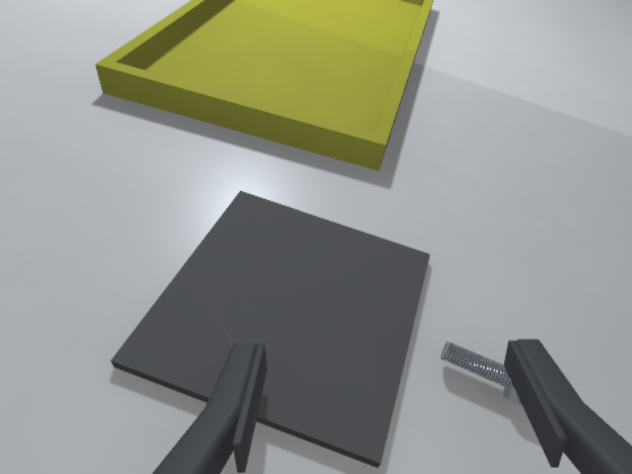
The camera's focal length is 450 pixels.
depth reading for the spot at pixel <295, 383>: 16 cm.
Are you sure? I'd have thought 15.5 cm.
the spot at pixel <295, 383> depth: 16 cm.
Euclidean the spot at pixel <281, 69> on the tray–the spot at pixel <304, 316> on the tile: 20.6 cm.
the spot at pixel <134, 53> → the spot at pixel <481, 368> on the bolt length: 26.6 cm.
